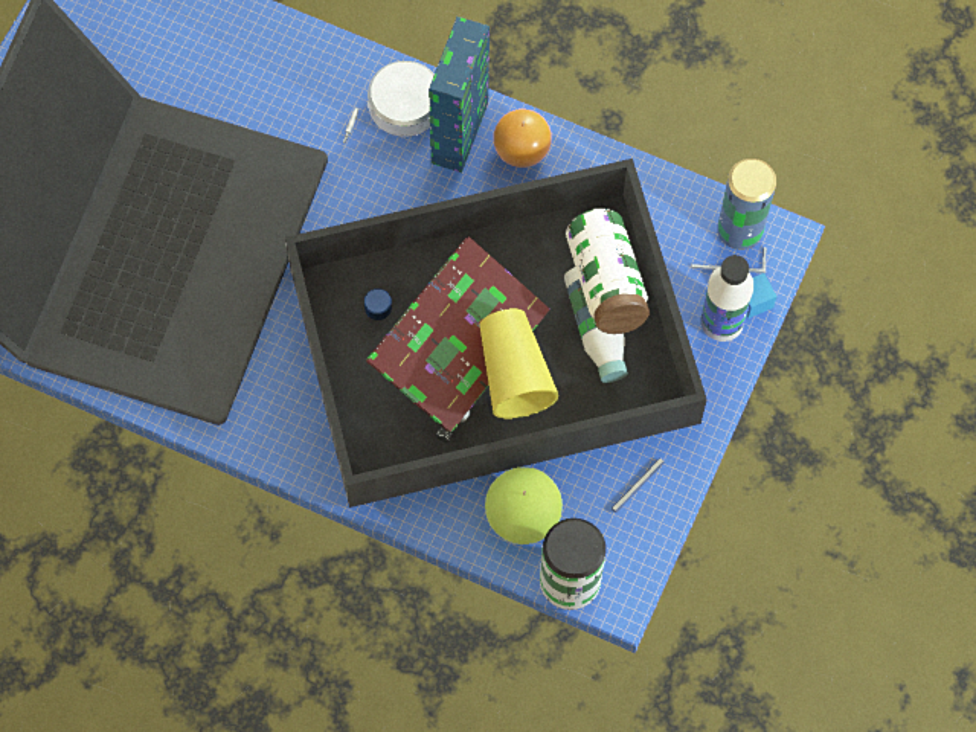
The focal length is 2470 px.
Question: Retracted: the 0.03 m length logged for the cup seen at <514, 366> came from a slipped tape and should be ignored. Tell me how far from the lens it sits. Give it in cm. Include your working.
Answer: Physical size ≈ 11.8 cm
Opposite edges: (495, 312), (529, 413)
Size in pixels = √((529 - 495)² + (413 - 312)²) = 107 px
Distance = focal length × physical size / size in pixels = 2470 × 11.8 / 107 = 272.4 cm
